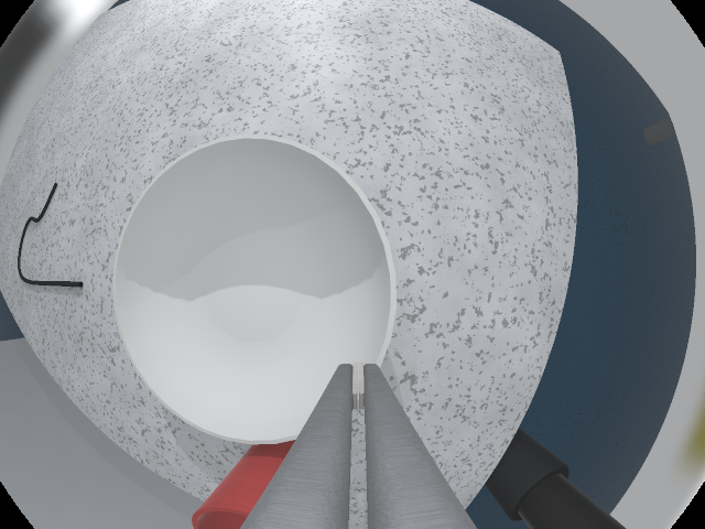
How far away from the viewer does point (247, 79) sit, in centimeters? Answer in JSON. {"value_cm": 18.1}
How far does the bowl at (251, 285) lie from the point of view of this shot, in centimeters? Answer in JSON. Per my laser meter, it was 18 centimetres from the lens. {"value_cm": 18}
